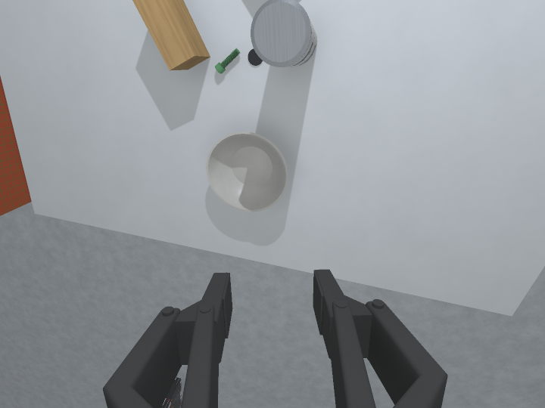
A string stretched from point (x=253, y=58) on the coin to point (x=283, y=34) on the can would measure 14.5 cm.
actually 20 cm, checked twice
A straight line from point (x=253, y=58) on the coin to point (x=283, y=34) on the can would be 20 cm long.
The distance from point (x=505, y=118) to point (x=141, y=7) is 62.4 cm.
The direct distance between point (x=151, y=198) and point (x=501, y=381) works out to 286.2 cm.
